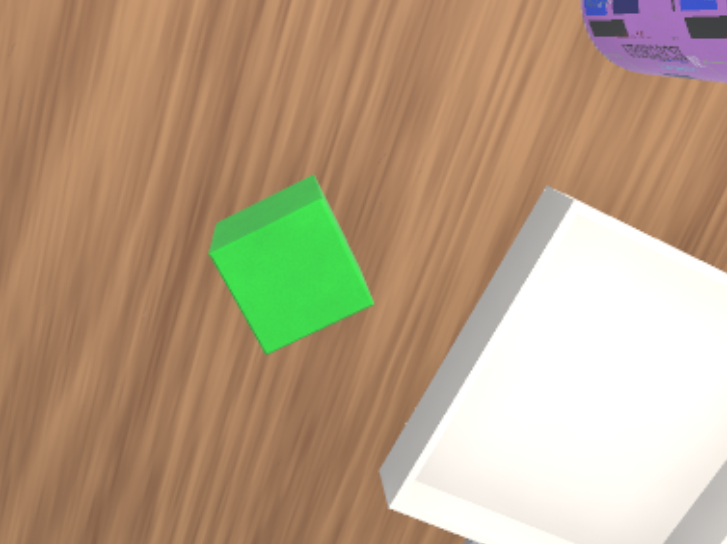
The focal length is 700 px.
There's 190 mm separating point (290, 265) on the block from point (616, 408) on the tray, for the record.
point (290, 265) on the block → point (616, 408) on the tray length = 190 mm
